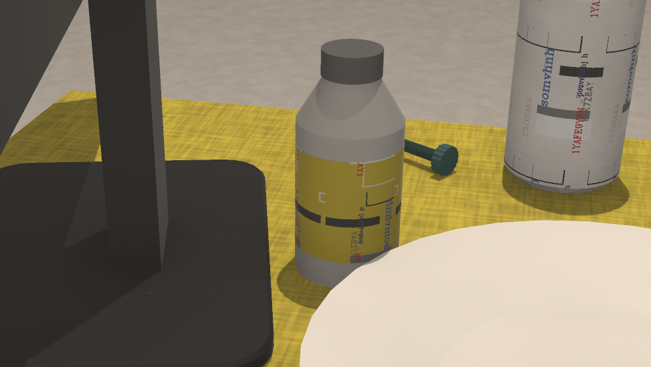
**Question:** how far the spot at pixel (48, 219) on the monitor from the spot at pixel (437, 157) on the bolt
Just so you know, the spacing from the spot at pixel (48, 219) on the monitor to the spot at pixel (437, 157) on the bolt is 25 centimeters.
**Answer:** 25 centimeters.

